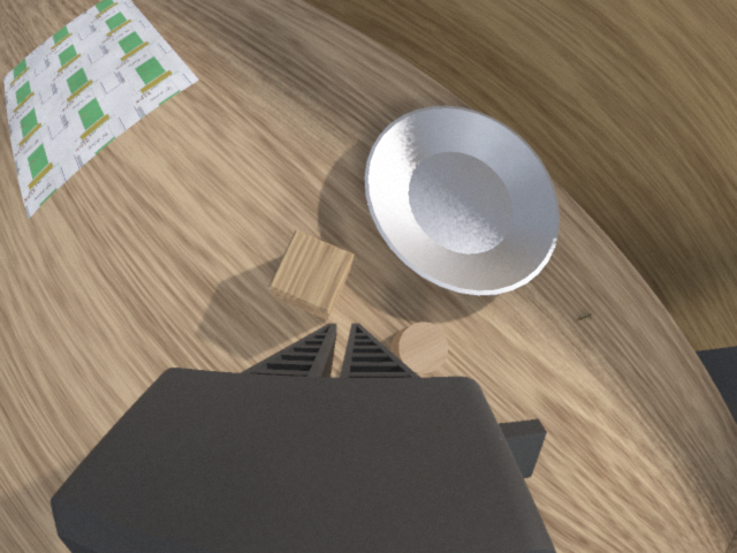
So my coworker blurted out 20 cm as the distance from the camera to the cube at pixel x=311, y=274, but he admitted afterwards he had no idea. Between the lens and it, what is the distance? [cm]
~20.4 cm
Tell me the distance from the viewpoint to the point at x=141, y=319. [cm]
~22.1 cm
